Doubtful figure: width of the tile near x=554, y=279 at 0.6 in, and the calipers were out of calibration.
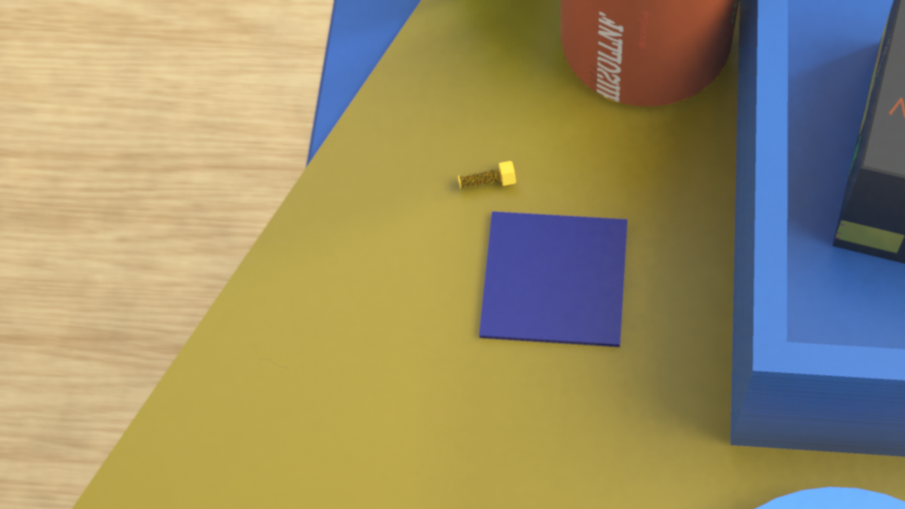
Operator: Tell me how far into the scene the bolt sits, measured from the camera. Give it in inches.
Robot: 23.6 in
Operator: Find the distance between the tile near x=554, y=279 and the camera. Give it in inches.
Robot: 22.8 in
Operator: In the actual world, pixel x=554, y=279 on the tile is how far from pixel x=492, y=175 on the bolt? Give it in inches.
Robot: 2.1 in
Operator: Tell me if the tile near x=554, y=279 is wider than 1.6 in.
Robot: Yes
